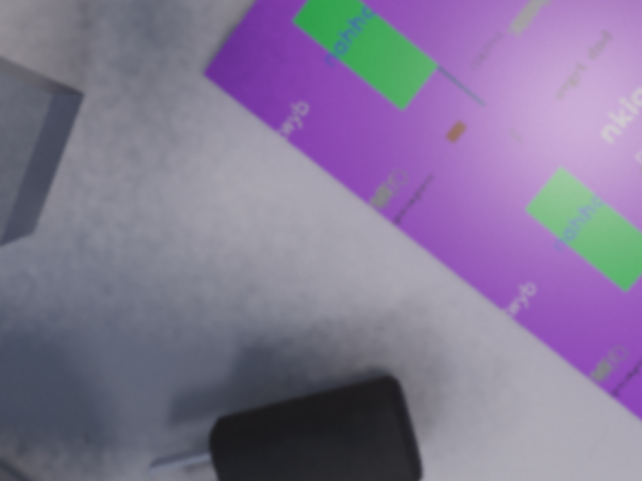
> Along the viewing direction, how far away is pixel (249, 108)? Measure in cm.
~21 cm.
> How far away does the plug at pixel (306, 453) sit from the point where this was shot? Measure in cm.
~21.3 cm.
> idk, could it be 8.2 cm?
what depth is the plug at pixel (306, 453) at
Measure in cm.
~21.3 cm.
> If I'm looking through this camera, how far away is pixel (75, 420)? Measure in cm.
~23.6 cm.
